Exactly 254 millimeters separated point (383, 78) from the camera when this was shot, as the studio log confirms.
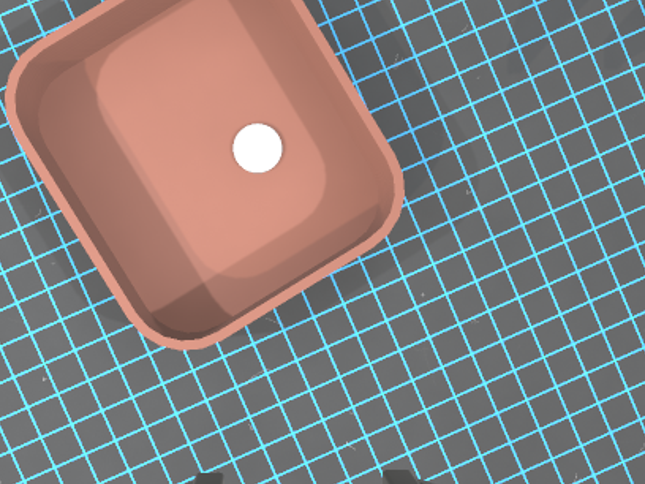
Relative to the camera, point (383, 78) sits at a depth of 254 millimeters.
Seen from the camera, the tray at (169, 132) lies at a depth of 238 millimeters.
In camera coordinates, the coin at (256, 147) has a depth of 241 millimeters.
